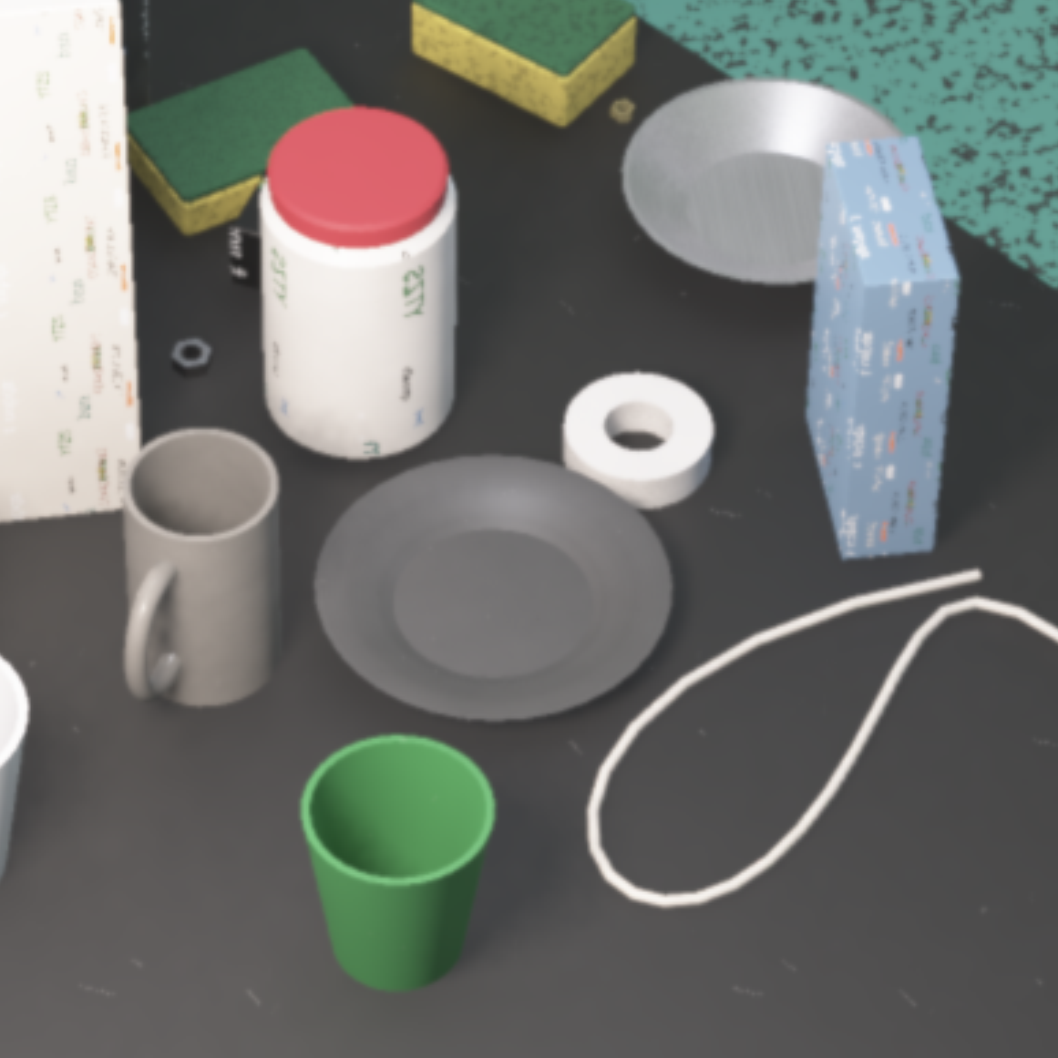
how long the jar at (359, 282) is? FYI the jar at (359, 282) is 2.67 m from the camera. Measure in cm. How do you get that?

Depth ≈ 267.0 cm (your figure)
Endpoints: (358, 110), (358, 455)
Apparent size = 455 − 110 = 345 px
Focal length ≈ 5370 px
Actual size = depth × apparent size / focal length = 267.0 × 345 / 5370 = 17.2 cm
